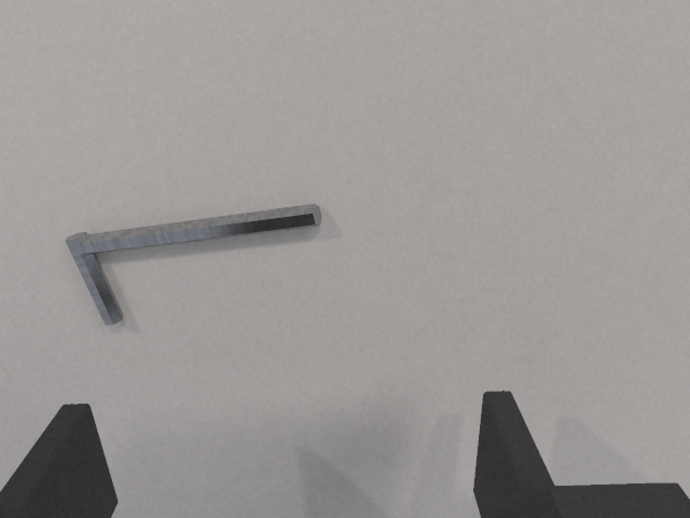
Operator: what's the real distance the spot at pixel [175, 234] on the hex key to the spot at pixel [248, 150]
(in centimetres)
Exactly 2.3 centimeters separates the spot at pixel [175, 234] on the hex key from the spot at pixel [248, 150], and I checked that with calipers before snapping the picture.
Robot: 2.3 centimeters
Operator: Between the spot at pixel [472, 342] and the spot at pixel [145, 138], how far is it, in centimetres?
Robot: 7.5 centimeters
